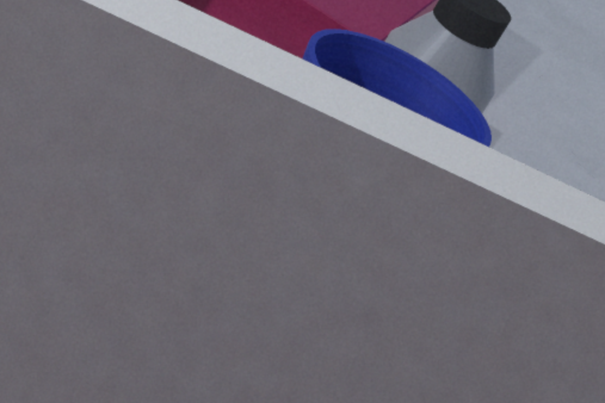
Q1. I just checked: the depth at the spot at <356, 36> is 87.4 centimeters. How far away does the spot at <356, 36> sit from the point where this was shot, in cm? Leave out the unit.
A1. 87.4

